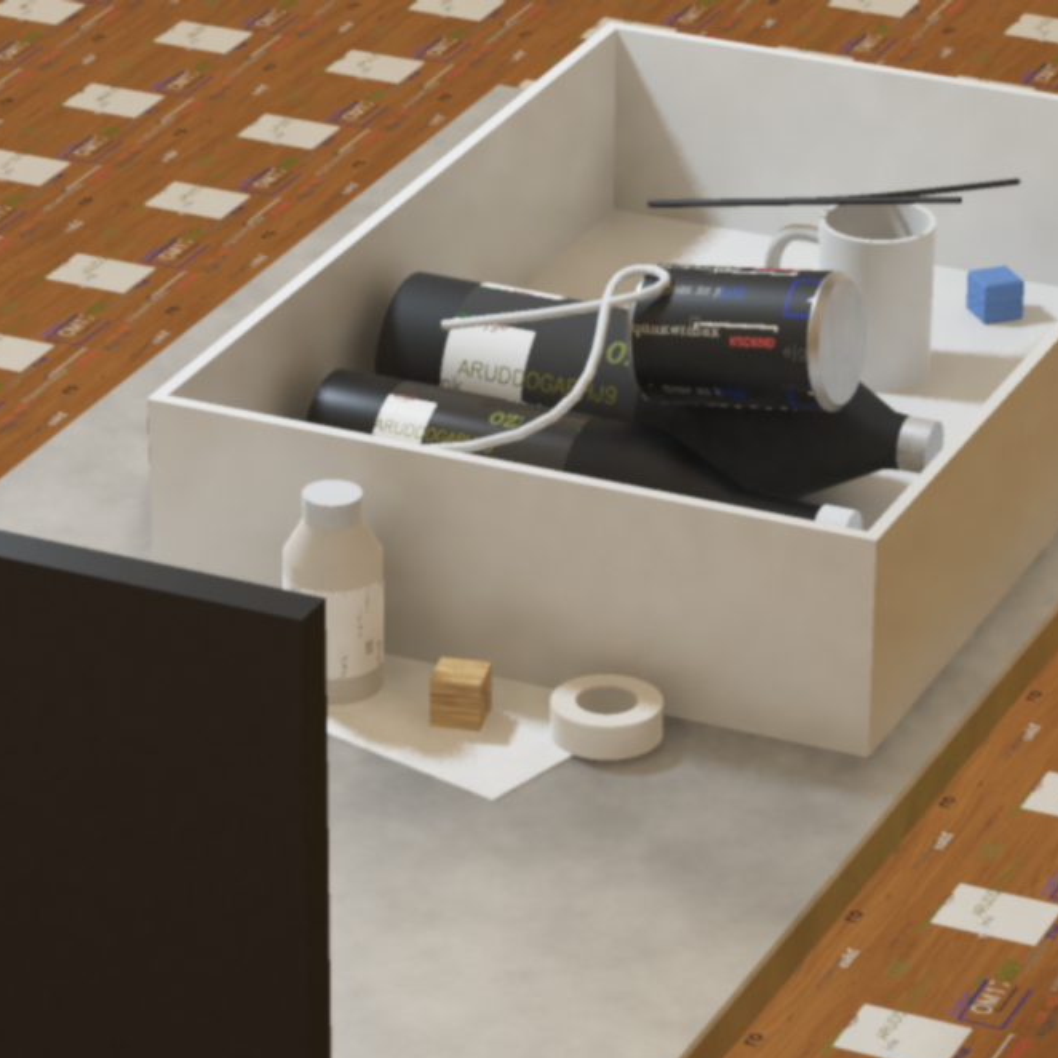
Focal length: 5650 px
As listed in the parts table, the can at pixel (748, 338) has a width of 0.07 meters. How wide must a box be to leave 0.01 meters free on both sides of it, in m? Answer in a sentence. Going by the figure you gave, it's 0.09 meters.
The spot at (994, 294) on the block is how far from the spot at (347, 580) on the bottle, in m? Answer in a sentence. I get 0.58 meters.
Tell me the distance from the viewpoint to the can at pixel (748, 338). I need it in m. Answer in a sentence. The depth is 2.84 meters.
